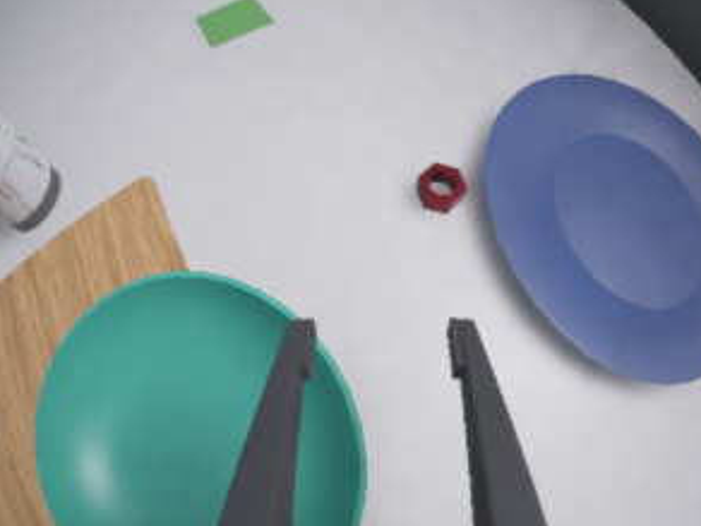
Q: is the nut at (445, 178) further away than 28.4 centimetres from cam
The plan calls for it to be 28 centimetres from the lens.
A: no
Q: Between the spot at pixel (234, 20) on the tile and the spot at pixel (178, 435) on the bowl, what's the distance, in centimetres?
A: That's roughly 32.5 centimetres.
